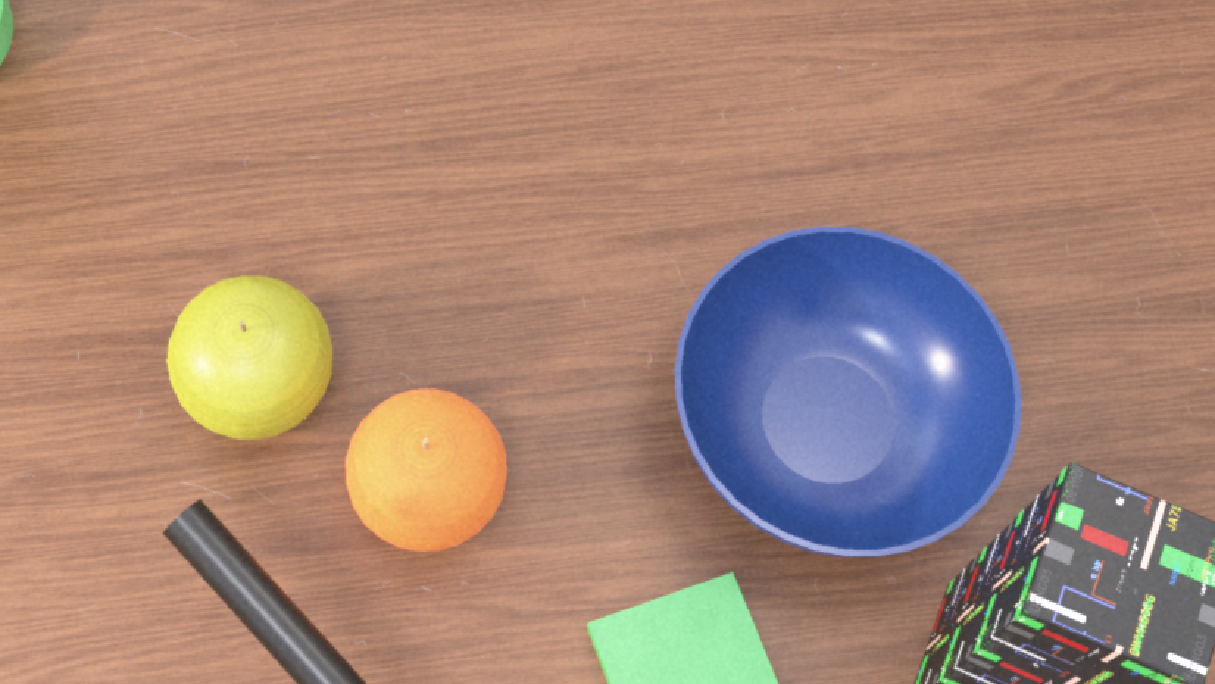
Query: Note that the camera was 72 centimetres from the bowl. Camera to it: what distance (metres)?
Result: 0.72
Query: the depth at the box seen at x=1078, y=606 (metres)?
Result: 0.537
